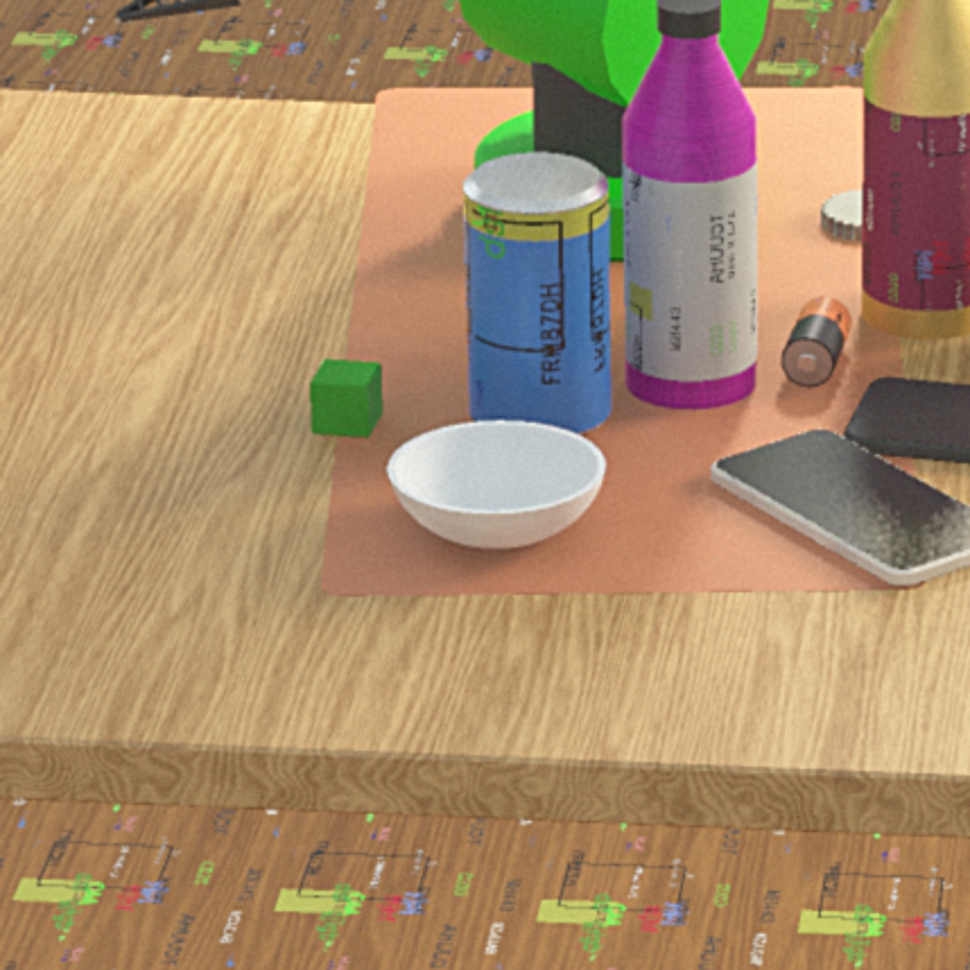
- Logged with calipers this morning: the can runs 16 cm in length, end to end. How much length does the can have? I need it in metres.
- 0.16 m
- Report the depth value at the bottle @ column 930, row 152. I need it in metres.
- 3.27 m
